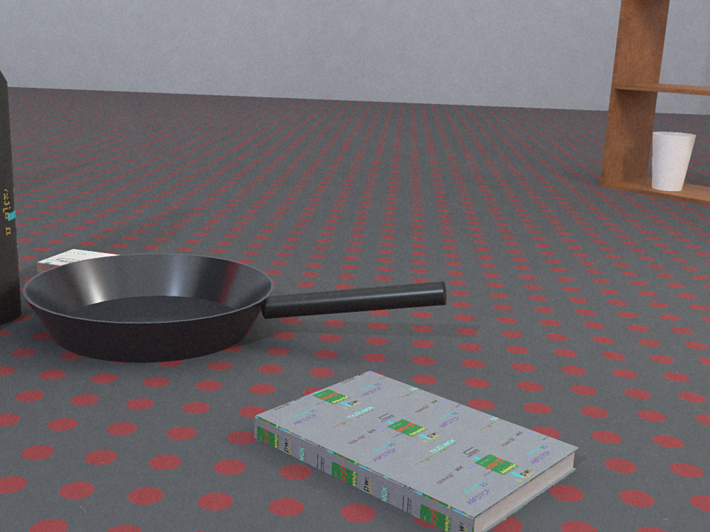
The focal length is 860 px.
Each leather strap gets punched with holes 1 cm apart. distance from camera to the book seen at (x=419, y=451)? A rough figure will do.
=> 59 cm
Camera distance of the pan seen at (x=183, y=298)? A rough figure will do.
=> 93 cm
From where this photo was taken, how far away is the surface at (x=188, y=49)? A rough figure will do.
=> 386 cm
